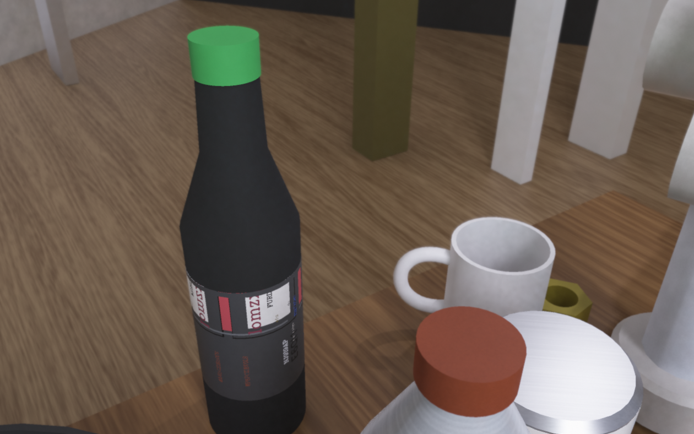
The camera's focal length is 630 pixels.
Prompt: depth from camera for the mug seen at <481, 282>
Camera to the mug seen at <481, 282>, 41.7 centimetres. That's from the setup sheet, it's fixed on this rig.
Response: 41.7 centimetres

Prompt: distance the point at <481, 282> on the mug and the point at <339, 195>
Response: 152.8 centimetres

